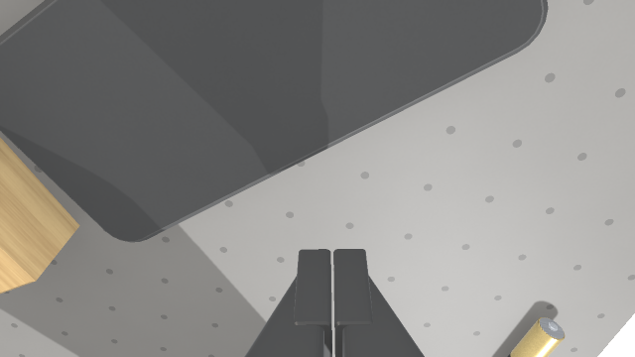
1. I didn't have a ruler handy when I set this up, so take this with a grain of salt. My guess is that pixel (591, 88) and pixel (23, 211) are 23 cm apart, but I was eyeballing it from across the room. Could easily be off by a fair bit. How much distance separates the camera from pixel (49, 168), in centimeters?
13.5 cm
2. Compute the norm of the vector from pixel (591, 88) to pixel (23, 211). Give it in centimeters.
17.2 cm
